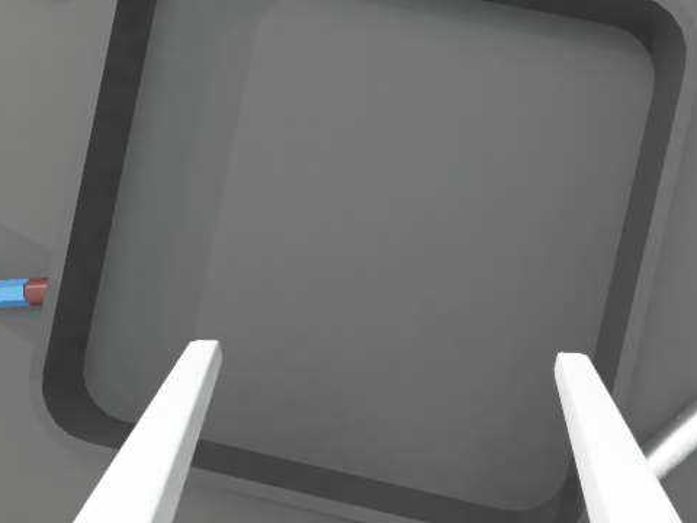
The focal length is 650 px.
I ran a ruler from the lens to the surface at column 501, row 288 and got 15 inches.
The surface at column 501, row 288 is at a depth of 15 inches.
